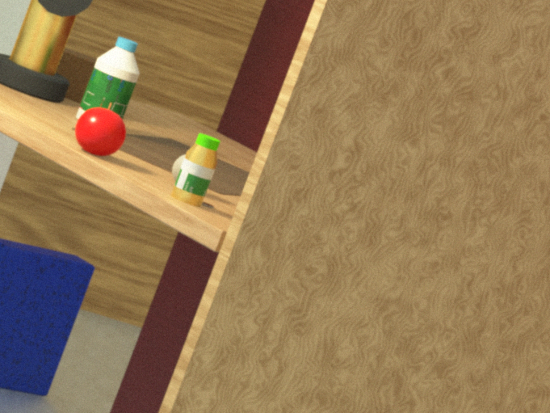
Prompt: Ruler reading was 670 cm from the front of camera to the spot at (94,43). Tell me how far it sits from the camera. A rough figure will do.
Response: 670 cm

